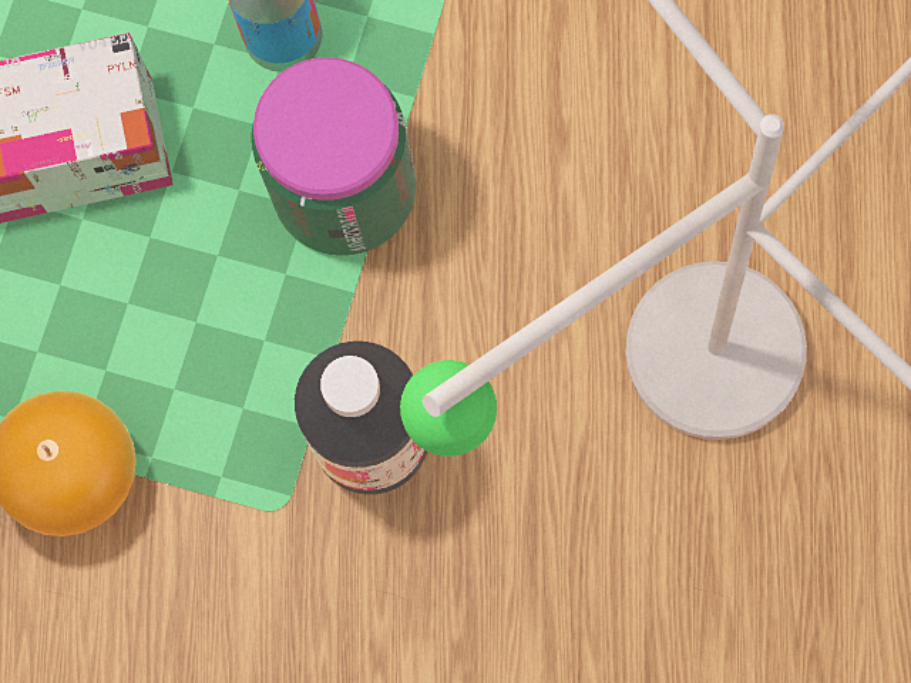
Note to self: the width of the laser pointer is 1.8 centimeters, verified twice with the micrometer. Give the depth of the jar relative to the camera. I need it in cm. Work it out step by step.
Physical span: about 8.3 cm
Endpoints: (261, 174), (407, 138)
Span in pixels = sqrt((407 - 261)^2 + (174 - 138)^2) = 150 px
Focal length: about 2400 px
Depth = focal length * physical span / span in pixels = 2400 * 8.3 / 150 = 132.8 cm
